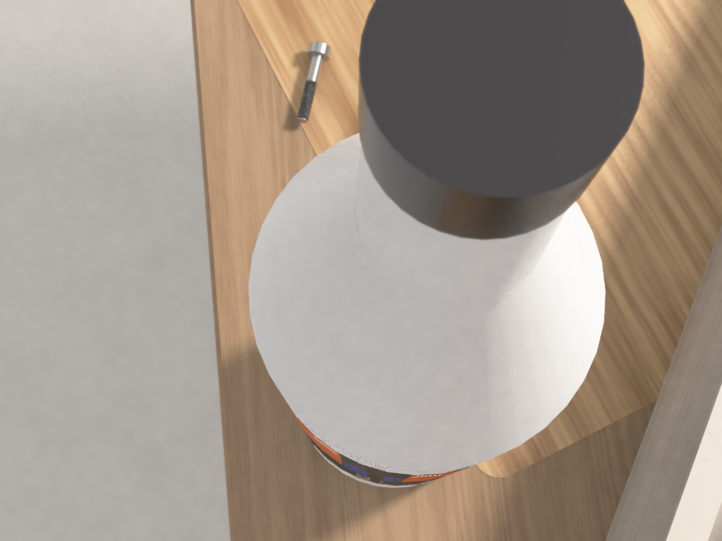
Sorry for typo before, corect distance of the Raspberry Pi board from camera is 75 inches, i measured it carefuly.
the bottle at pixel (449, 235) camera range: 5 inches
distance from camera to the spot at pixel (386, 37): 4.3 inches
